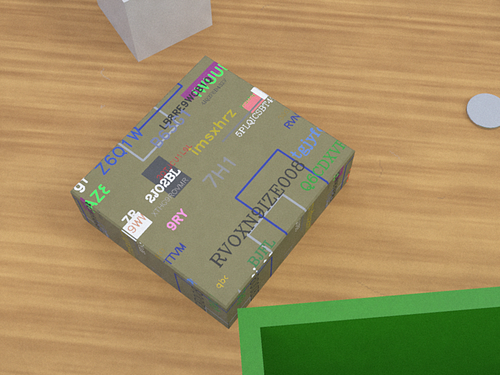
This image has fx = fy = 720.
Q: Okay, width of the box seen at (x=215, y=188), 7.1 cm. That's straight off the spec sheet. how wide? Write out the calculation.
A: Actual size = 7.1 cm (given)
So the width is 7.1 cm.
